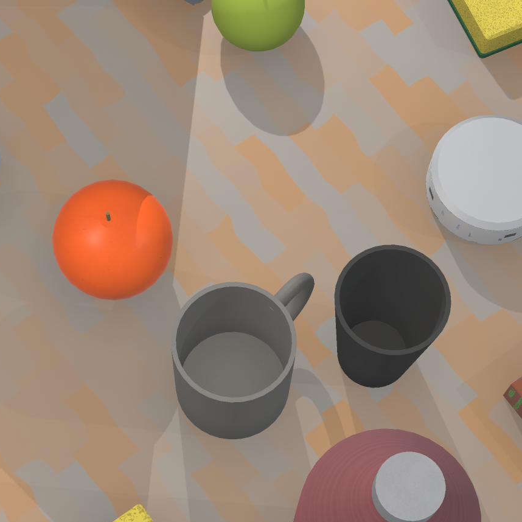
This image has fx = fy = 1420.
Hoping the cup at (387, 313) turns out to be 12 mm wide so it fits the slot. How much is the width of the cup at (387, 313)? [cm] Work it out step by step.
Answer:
Depth ≈ 84.0 cm
Endpoints: (335, 318), (449, 312)
Size in pixels = √((449 − 335)² + (318 − 312)²) = 114 px
True size = depth × size in pixels ÷ focal length = 84.0 × 114 ÷ 1420 = 6.7 cm
